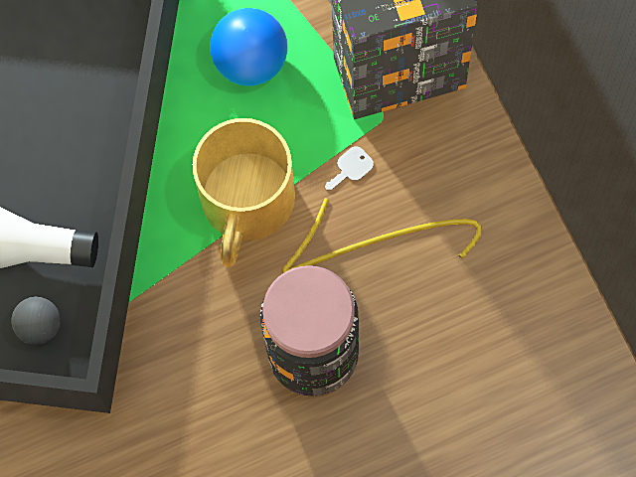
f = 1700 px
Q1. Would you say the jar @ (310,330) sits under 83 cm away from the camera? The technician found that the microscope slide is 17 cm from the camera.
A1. no

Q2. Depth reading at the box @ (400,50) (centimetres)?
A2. 136

